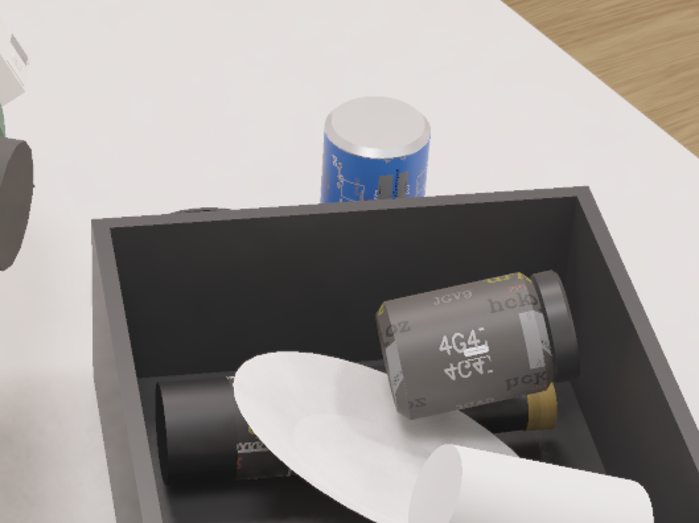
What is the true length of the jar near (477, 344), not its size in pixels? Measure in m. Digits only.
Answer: 0.11
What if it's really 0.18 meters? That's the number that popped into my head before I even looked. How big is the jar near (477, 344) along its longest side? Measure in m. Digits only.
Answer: 0.11
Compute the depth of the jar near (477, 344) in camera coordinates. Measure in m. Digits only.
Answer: 1.33
